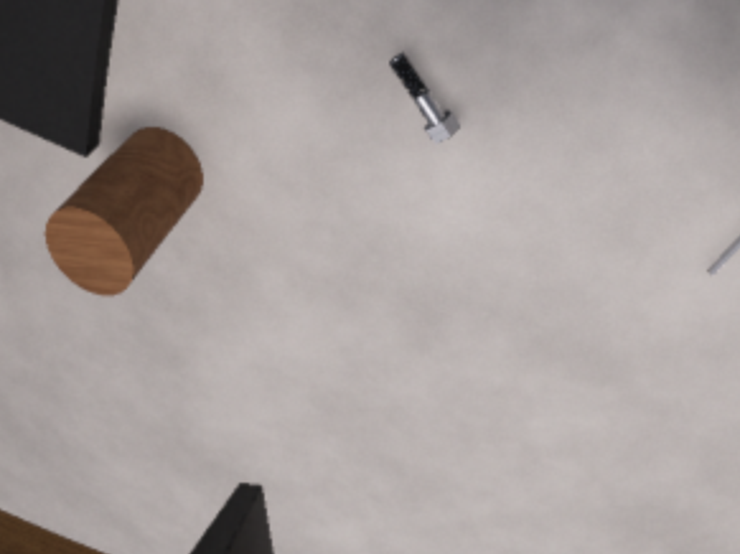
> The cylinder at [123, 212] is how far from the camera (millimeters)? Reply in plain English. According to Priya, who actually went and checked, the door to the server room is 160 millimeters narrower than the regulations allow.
The distance between the lens and the cylinder at [123, 212] is 246 millimeters.
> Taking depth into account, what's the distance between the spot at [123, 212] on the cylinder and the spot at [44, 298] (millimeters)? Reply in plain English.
Straight-line distance, the spot at [123, 212] on the cylinder to the spot at [44, 298]: 136 millimeters.
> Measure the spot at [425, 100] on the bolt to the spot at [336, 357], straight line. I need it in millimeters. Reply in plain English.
The distance from the spot at [425, 100] on the bolt to the spot at [336, 357] is 126 millimeters.
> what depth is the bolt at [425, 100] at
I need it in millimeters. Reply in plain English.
The bolt at [425, 100] is at a depth of 237 millimeters.
